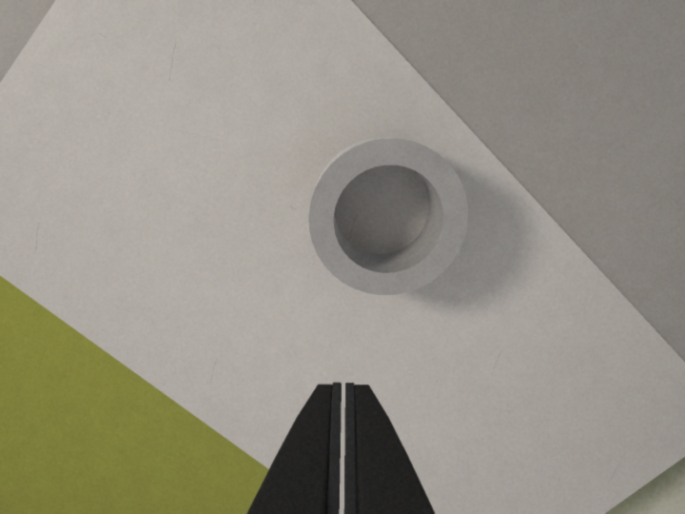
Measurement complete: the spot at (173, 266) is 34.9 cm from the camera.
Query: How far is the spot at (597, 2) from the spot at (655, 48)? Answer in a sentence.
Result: The straight-line distance between the spot at (597, 2) and the spot at (655, 48) is 5.6 cm.
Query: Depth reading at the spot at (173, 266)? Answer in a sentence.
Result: The depth of the spot at (173, 266) is 34.9 cm.
